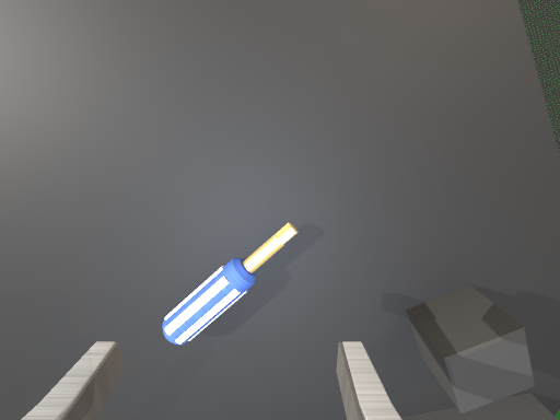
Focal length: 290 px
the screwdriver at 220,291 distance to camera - 15.5 centimetres
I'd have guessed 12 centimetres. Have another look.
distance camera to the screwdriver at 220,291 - 15.5 centimetres
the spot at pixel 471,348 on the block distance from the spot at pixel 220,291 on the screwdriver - 13.1 centimetres
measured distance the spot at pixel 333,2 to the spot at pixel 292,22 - 2 centimetres
